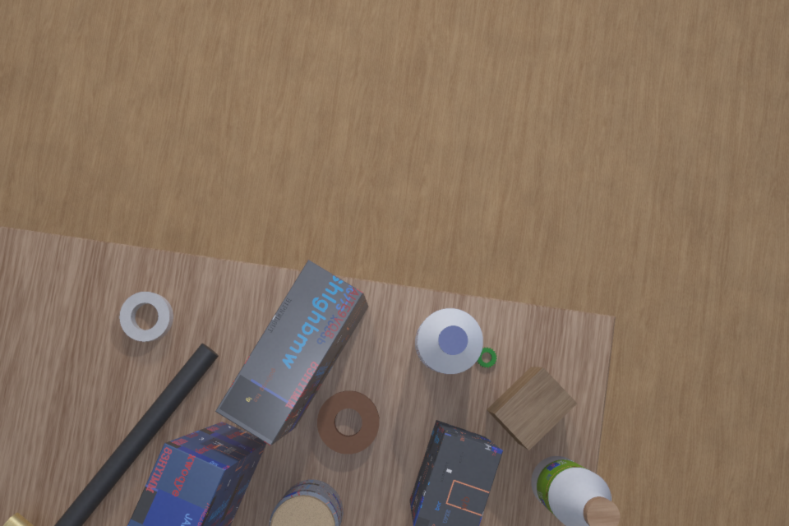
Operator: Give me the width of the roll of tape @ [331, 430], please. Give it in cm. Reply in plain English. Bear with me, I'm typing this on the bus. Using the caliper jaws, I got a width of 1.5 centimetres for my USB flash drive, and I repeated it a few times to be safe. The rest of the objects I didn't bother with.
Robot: Around 7 centimetres across.
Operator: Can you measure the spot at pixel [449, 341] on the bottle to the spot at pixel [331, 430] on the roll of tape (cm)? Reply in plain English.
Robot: ~20.5 centimetres
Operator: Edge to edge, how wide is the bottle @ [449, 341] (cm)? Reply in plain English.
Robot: I'd estimate 7.1 centimetres.
